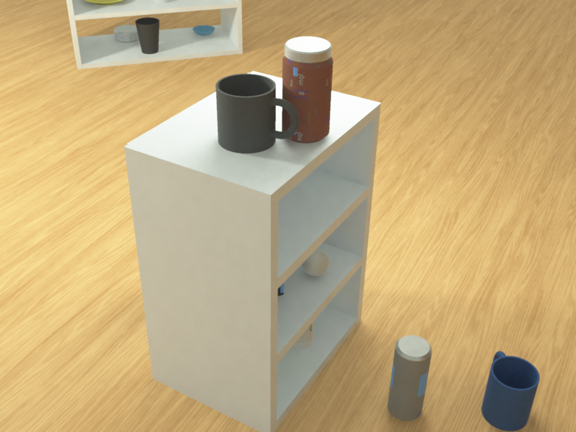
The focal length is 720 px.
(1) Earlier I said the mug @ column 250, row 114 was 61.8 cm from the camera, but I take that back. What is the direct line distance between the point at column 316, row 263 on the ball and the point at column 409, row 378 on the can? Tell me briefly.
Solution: About 22.1 cm, straight-line.
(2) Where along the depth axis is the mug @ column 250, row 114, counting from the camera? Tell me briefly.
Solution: 89.5 cm or so.
